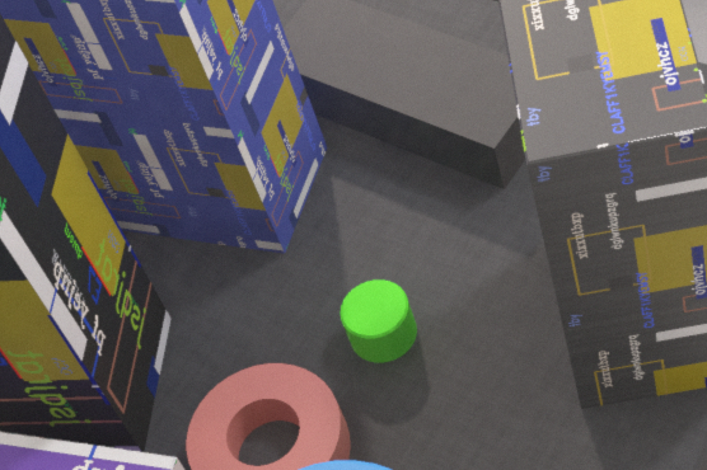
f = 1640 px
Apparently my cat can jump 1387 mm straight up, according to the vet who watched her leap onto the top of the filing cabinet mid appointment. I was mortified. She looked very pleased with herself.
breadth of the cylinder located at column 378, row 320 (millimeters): 29
